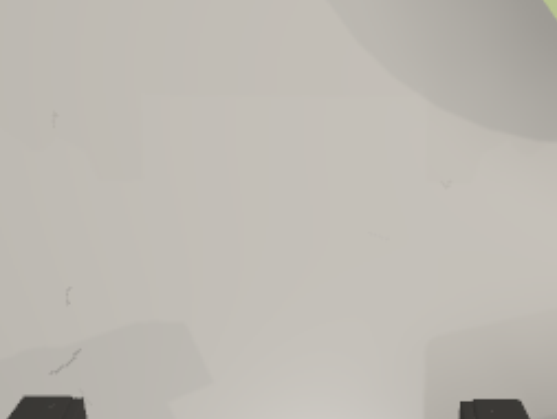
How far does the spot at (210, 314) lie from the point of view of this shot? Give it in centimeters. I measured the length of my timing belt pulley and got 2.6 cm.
19 cm

